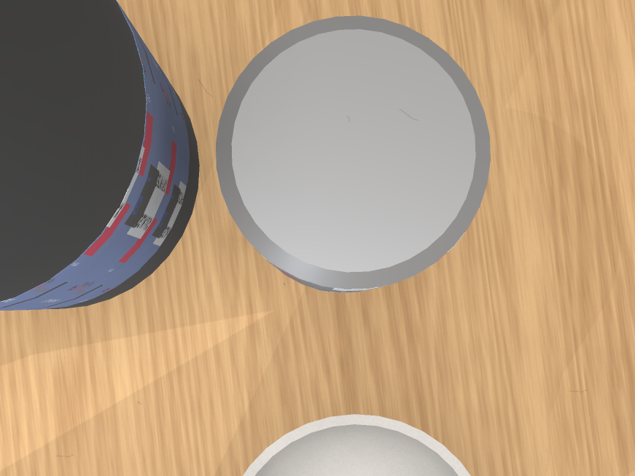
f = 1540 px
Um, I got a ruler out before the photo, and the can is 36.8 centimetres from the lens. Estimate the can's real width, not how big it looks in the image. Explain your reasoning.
Depth ≈ 36.8 cm (from the question)
Edges: (226, 203), (480, 101)
Size in the image = sqrt((480 - 226)^2 + (203 - 101)^2) = 274 px
Physical size = depth * size in the image / focal length = 36.8 * 274 / 1540 = 6.5 cm
